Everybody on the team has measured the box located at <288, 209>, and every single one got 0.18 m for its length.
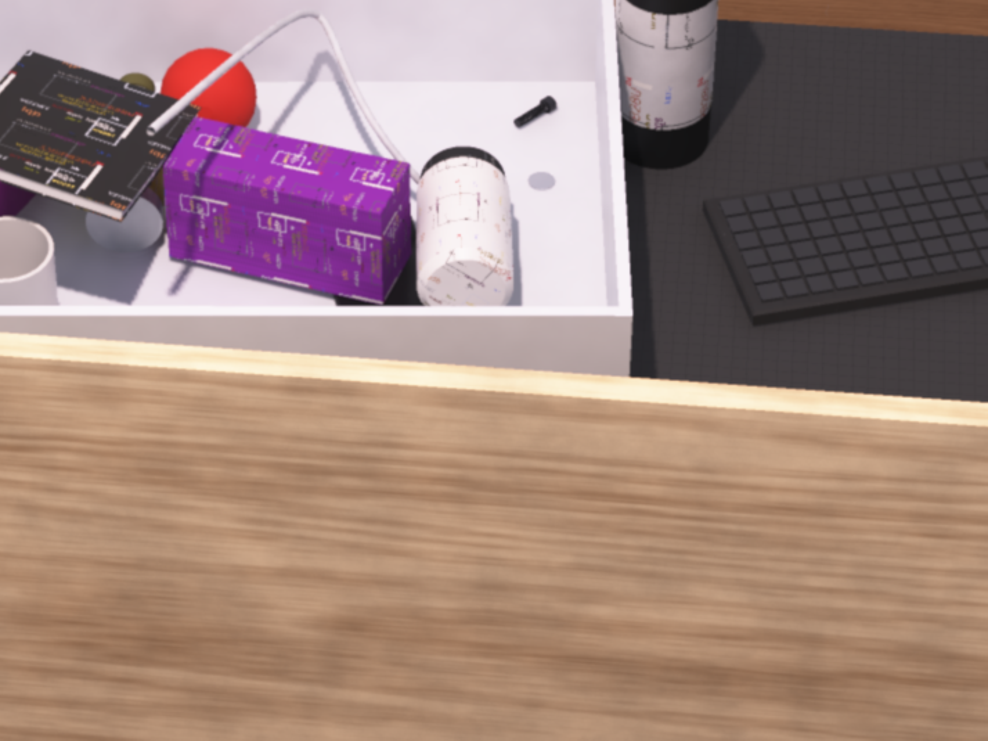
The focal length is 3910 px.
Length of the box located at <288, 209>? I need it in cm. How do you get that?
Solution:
Real size = 18.0 cm, as given
No estimate is needed, so the answer is 18.0 cm.
